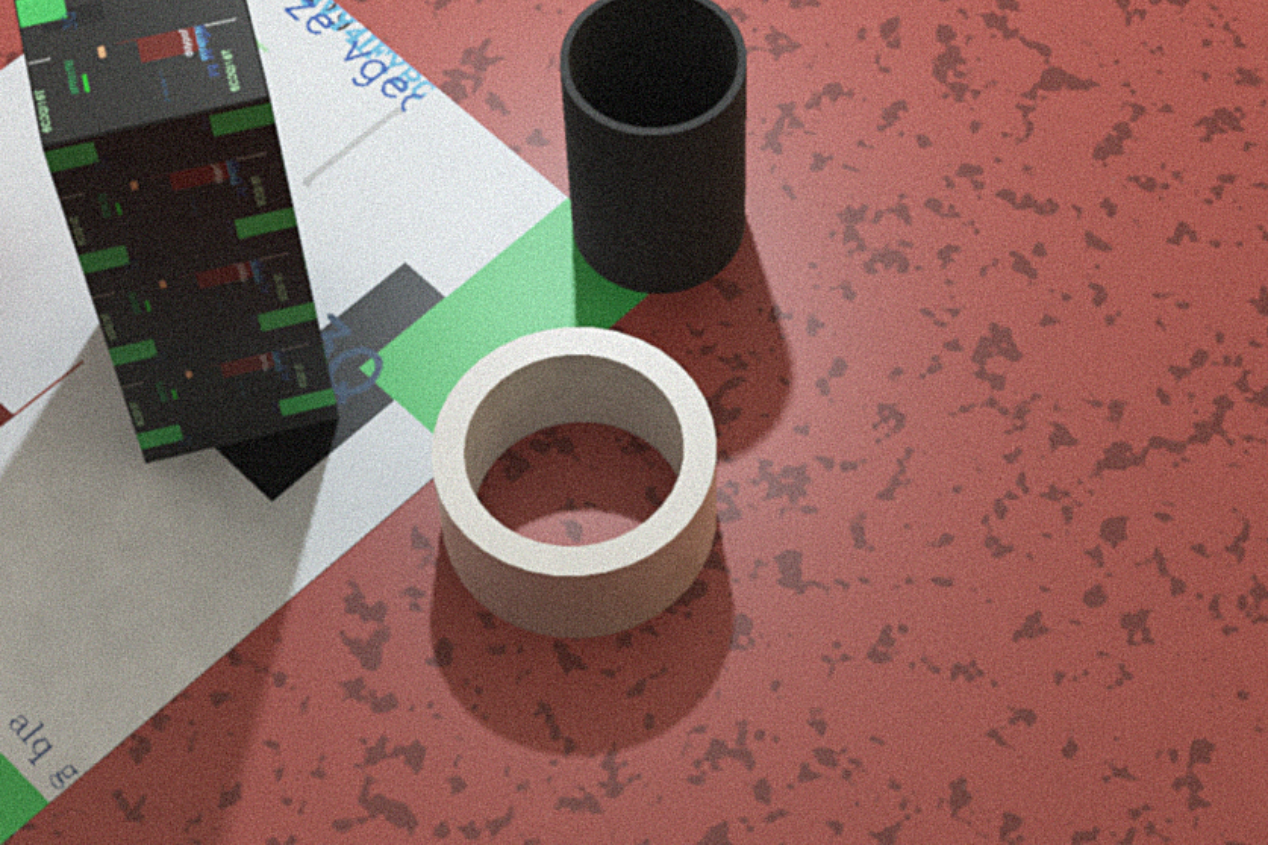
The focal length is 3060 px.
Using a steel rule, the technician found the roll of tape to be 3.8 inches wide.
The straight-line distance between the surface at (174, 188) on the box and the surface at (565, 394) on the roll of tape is 7.3 inches.
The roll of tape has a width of 3.8 inches.
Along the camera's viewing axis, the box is 38.5 inches out.
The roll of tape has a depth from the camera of 43.5 inches.
